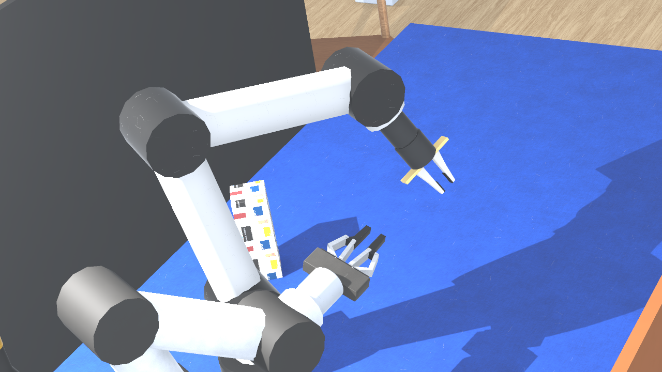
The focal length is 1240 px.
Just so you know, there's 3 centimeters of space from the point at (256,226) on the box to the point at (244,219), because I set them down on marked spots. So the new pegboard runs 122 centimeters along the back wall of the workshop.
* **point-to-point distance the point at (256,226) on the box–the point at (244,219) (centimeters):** 3
